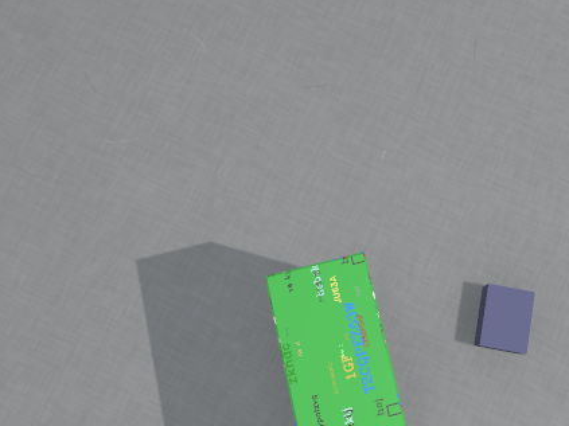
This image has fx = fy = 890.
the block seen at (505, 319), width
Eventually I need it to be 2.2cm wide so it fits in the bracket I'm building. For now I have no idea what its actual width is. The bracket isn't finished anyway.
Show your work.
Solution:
Depth ≈ 48.0 cm
Endpoints: (479, 315), (530, 322)
Apparent size = sqrt((530 - 479)^2 + (322 - 315)^2) = 51 px
True size = depth * apparent size / focal length = 48.0 * 51 / 890 = 2.8 cm
